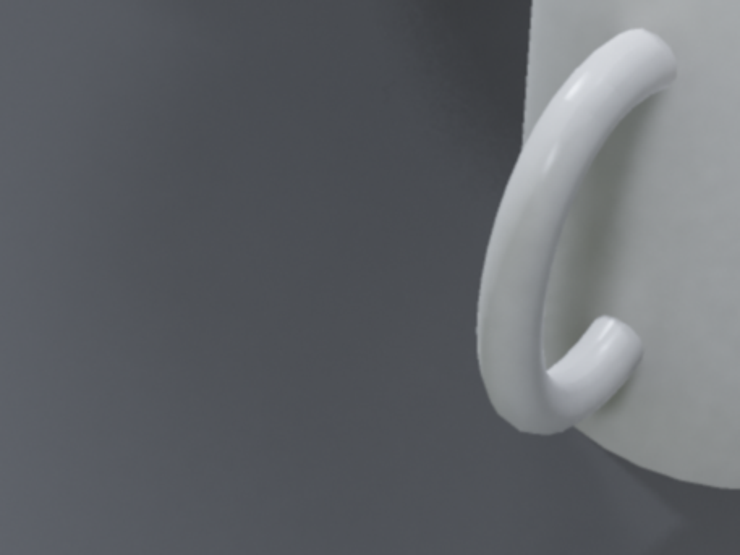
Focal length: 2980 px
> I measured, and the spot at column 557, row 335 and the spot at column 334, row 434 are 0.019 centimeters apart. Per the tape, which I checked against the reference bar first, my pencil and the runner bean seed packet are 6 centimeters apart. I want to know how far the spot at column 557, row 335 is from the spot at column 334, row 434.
I think there's been a mix-up: it looks like 4.2 centimeters, not 0.019 centimeters.
